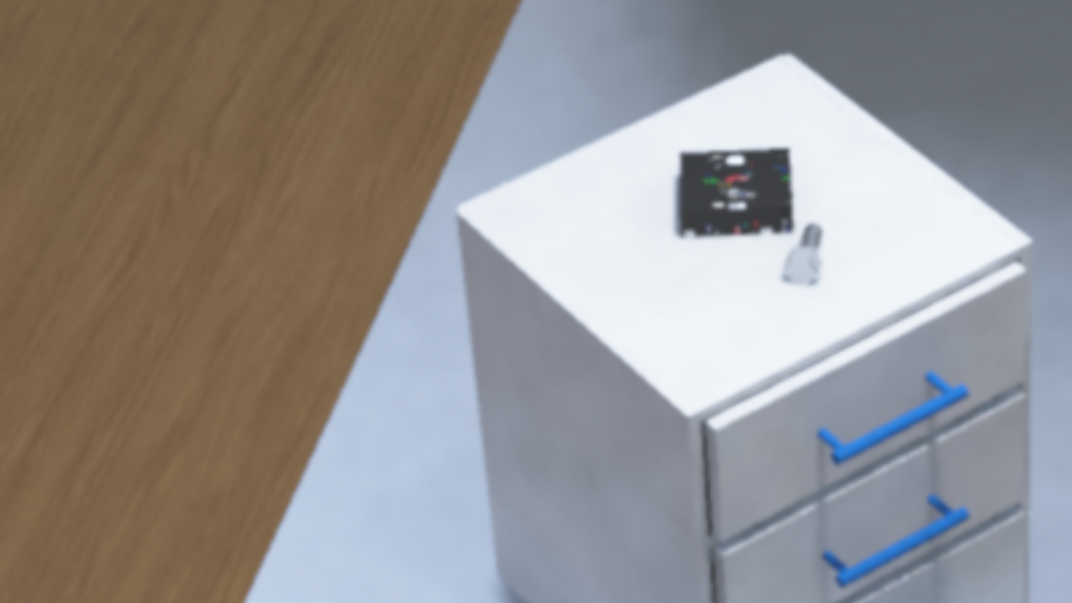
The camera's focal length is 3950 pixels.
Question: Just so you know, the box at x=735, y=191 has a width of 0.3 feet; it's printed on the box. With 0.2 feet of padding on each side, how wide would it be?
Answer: 0.7 feet

